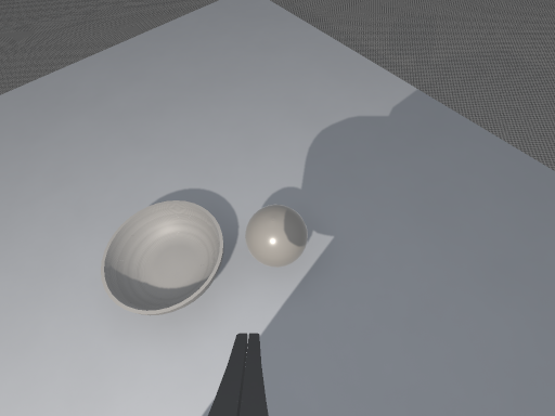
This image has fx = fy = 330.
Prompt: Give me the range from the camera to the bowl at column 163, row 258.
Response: I'd say 32.2 centimeters.

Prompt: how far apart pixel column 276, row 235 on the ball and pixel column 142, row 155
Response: Looks like 23.5 centimeters.

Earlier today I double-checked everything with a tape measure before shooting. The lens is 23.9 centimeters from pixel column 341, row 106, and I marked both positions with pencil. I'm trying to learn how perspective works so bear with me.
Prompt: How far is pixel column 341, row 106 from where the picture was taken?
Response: You said it's 23.9 centimeters.

